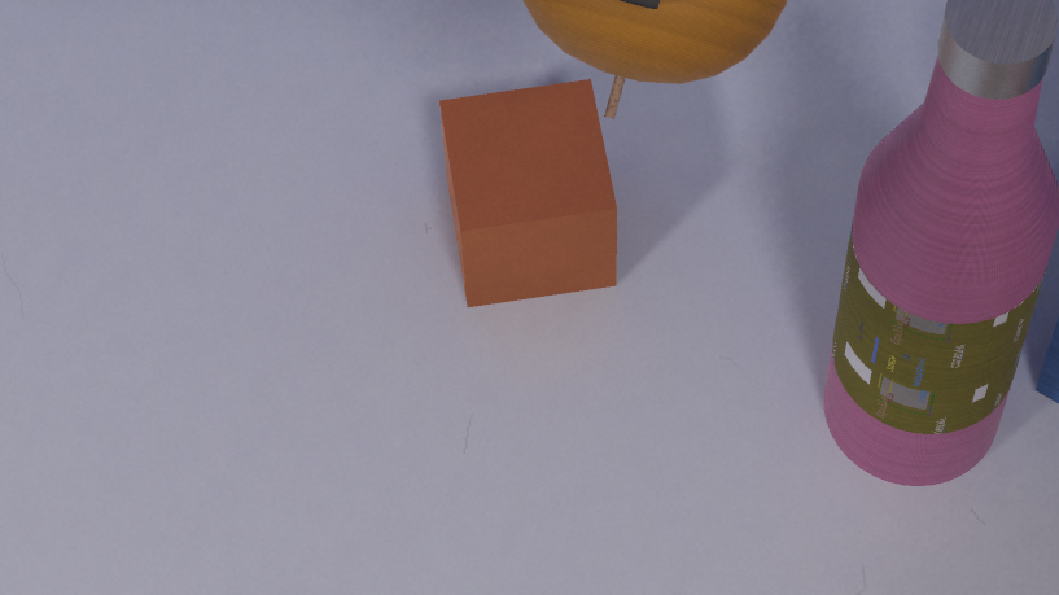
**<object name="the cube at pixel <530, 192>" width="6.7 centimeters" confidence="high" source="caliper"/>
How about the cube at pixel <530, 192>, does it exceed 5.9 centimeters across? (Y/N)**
Y

